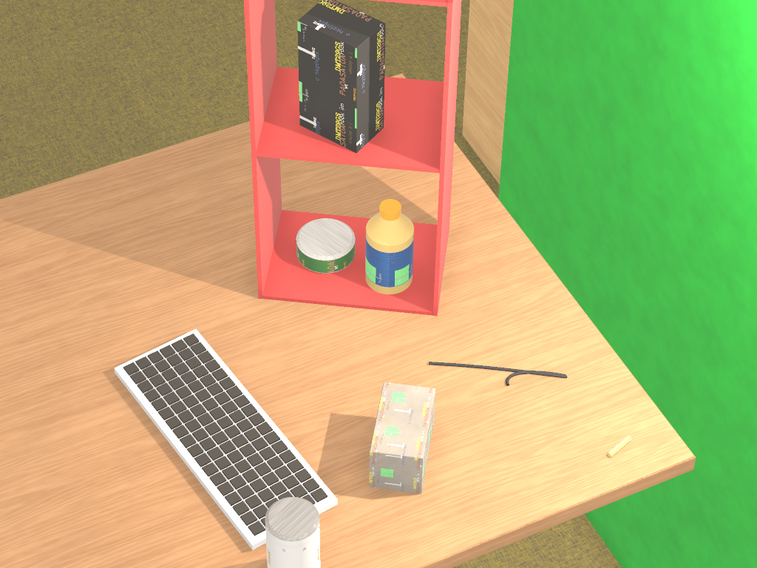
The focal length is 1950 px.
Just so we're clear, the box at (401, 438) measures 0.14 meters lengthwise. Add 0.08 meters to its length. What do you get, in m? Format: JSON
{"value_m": 0.22}
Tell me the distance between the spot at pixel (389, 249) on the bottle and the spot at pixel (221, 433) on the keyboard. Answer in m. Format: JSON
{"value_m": 0.36}
